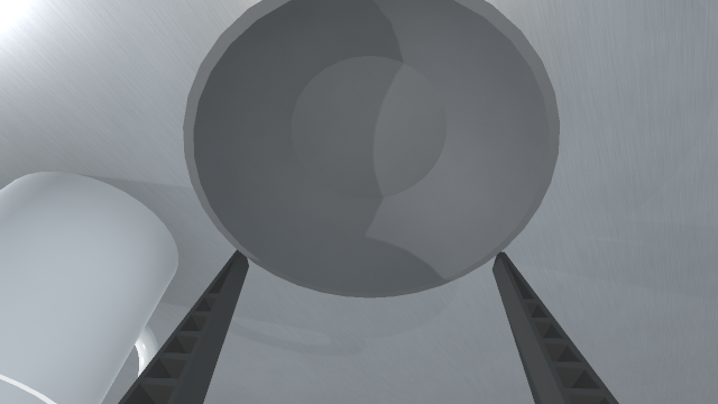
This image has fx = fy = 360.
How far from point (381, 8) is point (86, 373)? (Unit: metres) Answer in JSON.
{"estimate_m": 0.157}
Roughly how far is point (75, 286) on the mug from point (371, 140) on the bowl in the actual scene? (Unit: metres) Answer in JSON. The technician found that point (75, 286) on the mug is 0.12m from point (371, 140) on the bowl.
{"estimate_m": 0.12}
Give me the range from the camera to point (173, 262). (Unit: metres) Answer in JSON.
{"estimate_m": 0.18}
